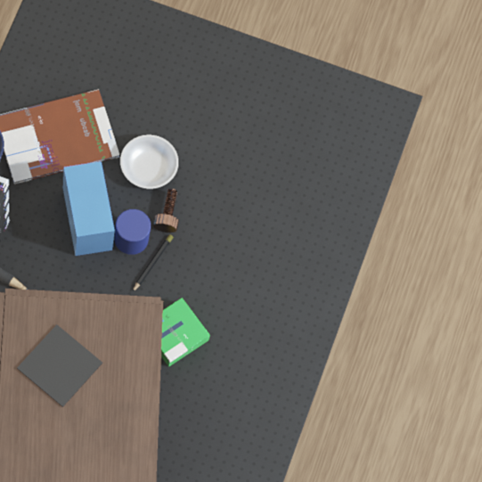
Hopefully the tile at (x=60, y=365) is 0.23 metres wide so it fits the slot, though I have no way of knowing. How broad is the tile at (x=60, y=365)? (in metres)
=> The tile at (x=60, y=365): about 0.09 metres.
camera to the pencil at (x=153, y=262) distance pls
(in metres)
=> About 3 metres from the camera.
